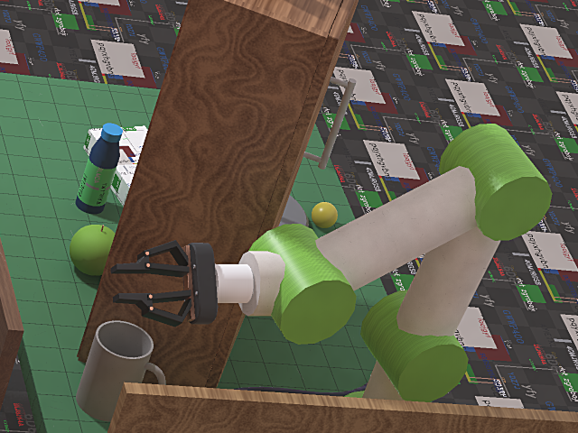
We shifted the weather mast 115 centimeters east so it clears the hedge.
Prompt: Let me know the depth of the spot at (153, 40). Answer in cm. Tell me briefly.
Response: Depth: 590 centimeters.

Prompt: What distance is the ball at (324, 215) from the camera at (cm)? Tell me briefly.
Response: Around 417 centimeters.

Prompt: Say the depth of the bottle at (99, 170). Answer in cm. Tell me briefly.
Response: Somewhere near 401 centimeters.

